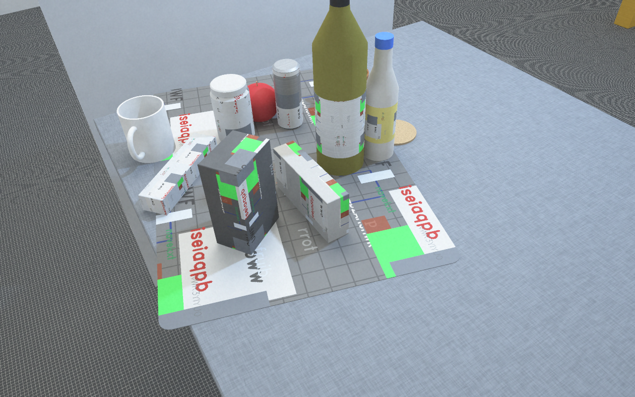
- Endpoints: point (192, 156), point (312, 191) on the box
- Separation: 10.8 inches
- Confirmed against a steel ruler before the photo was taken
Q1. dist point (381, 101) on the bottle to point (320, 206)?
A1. Roughly 8.9 inches

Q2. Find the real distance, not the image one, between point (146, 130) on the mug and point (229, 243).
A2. Roughly 11.5 inches

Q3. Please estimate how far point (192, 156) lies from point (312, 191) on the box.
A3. 10.8 inches

